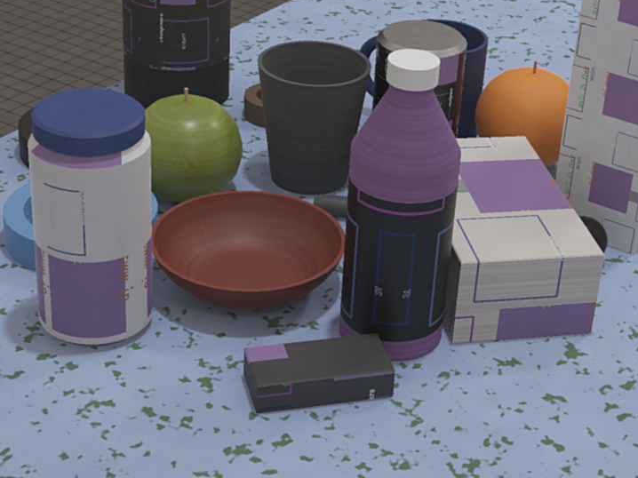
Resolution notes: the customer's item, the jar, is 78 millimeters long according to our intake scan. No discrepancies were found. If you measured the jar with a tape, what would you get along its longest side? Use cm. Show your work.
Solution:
Actual size = 7.8 cm (from the question)
No estimate is needed, so the answer is 7.8 cm.
